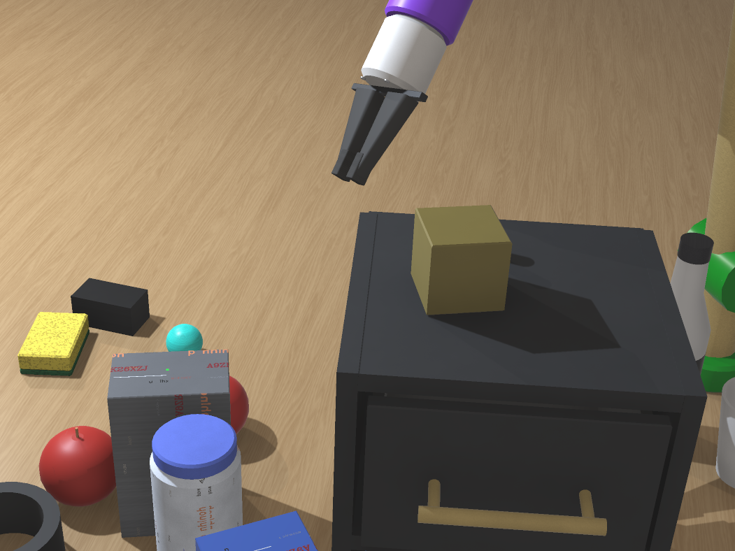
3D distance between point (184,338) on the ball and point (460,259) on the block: 20.5 inches
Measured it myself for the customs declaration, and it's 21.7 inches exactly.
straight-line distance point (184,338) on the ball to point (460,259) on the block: 21.7 inches
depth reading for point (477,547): 32.1 inches
